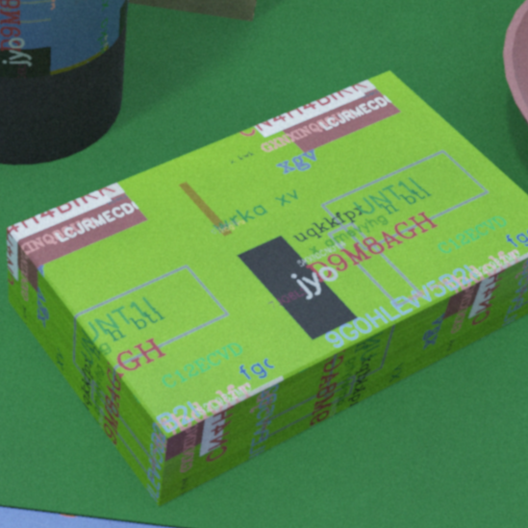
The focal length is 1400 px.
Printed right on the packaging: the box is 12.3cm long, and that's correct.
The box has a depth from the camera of 33.1cm.
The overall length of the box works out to 12.3cm.
